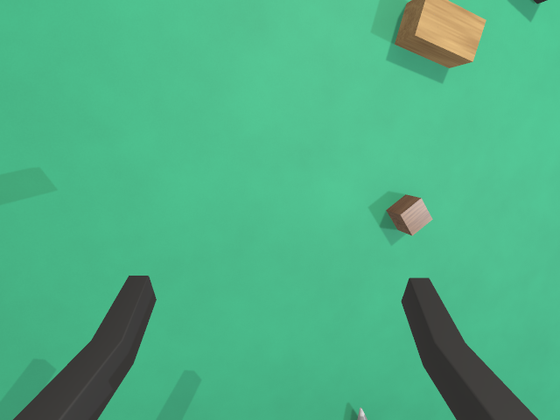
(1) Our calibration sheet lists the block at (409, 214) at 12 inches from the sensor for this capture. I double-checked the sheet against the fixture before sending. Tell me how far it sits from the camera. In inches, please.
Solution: 12
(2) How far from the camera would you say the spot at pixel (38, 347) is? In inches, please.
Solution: 10.3
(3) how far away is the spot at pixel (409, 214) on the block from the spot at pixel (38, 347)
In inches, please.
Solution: 12.4
